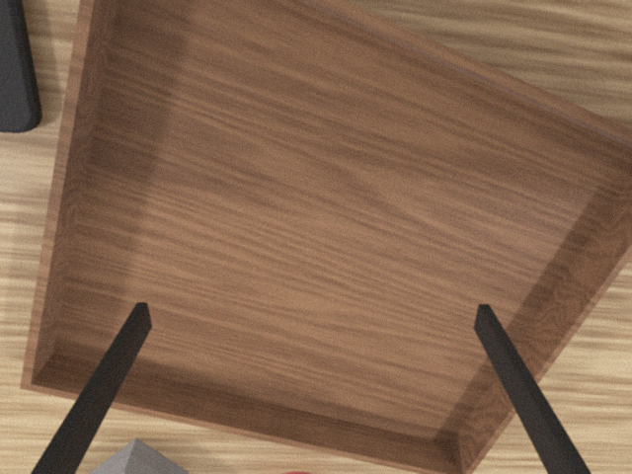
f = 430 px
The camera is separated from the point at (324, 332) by 25.2 cm.
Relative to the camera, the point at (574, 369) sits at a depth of 28.3 cm.
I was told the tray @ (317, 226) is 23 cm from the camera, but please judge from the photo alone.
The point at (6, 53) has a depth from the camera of 17.8 cm.
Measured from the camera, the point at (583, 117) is 18.6 cm away.
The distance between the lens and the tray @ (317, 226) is 22.5 cm.
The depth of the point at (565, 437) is 9 cm.
